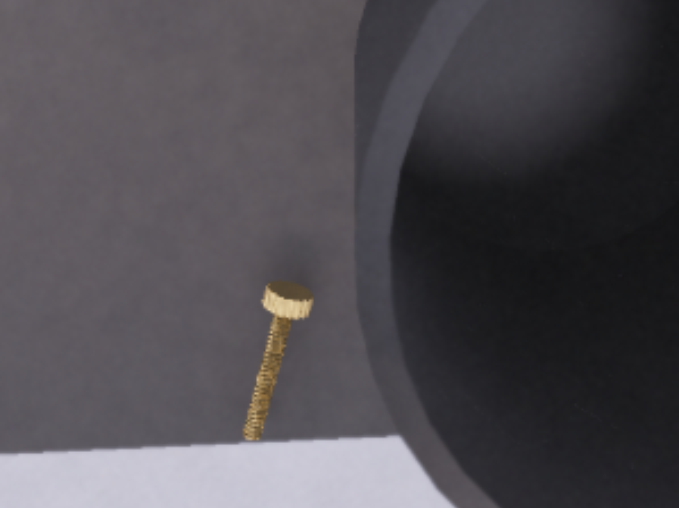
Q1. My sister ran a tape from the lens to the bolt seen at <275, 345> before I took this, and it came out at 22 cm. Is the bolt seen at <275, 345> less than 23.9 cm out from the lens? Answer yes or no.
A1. Yes

